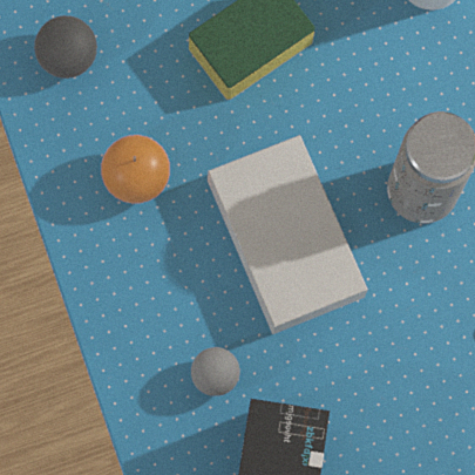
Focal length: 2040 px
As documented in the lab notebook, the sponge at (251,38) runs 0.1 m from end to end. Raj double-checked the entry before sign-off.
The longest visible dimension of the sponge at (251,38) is 0.1 m.
